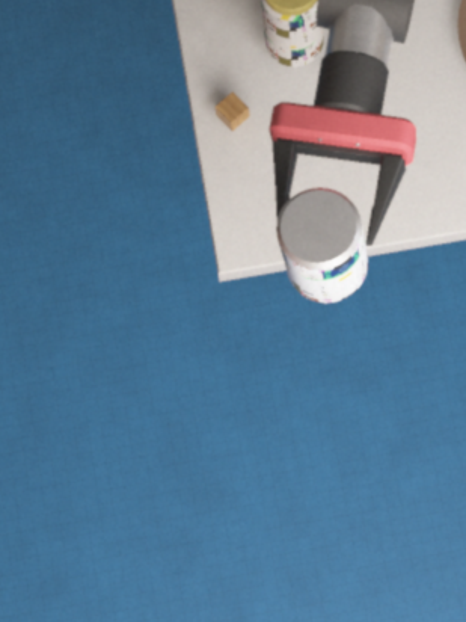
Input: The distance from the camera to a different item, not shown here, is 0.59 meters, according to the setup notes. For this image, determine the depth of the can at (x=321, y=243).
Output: ~1.66 meters
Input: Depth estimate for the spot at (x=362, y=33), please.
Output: ~1.74 meters
